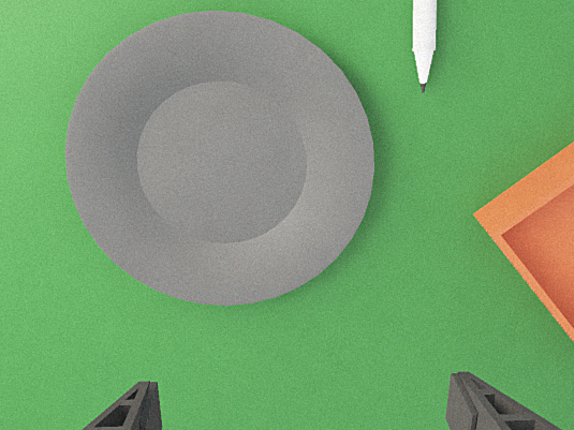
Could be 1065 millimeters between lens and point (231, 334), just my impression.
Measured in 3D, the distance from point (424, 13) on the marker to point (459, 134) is 82 millimeters.
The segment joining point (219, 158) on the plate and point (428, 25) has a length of 147 millimeters.
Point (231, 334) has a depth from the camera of 425 millimeters.
